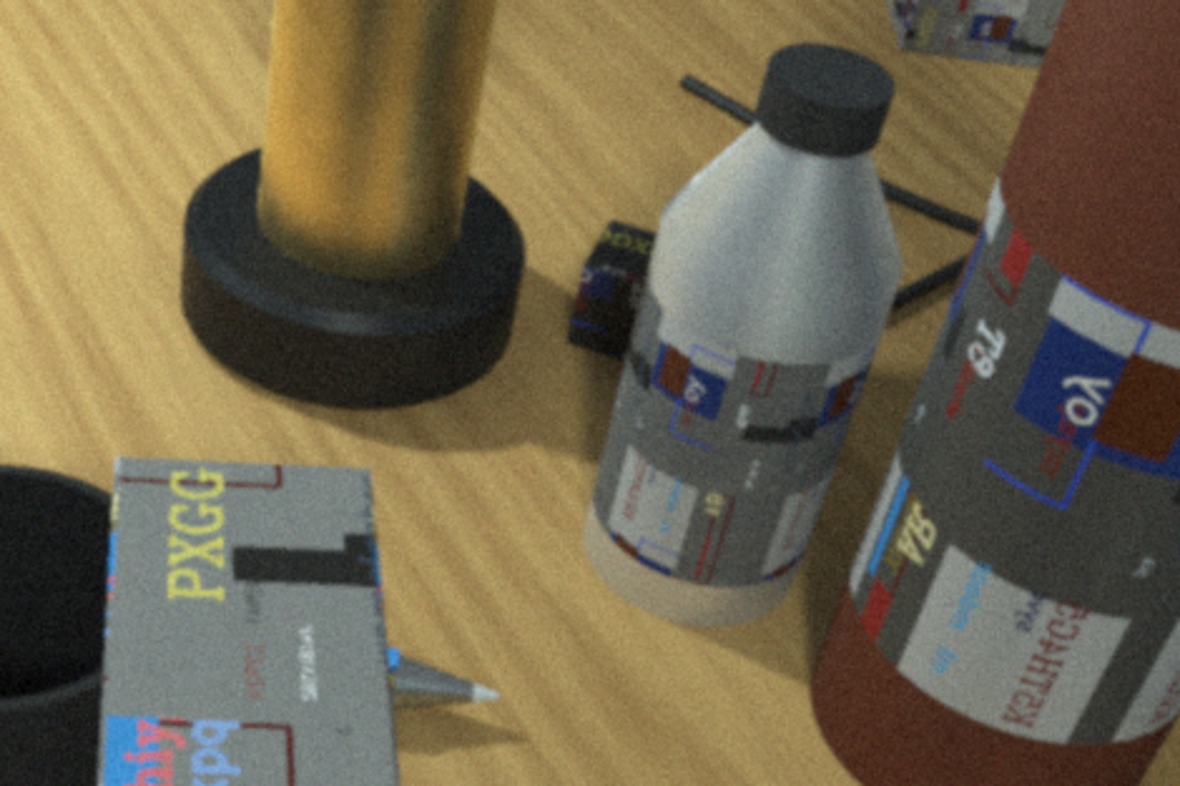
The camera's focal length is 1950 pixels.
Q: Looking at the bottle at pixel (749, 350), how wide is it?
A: Maybe 5.9 centimeters.
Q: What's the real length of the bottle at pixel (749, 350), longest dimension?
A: I'd say 15.7 centimeters.
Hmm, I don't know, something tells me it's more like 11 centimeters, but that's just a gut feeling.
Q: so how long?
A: Probably 15.7 centimeters.
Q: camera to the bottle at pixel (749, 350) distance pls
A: That's 47.3 centimeters.
